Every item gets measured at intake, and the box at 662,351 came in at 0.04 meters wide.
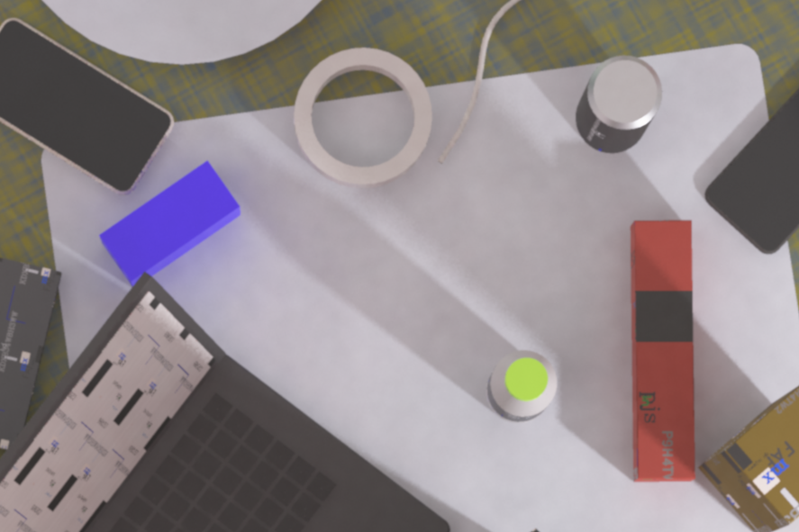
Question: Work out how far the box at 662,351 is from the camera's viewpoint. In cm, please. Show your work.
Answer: Actual span ~ 4.0 cm (as stated)
Endpoints: (631, 351), (692, 350)
Span in pixels = sqrt((692 - 631)**2 + (351 - 350)**2) = 61 px
Focal length ~ 4240 px
Distance from the camera = focal length * actual span / span in pixels = 4240 * 4.0 / 61 = 278.0 cm
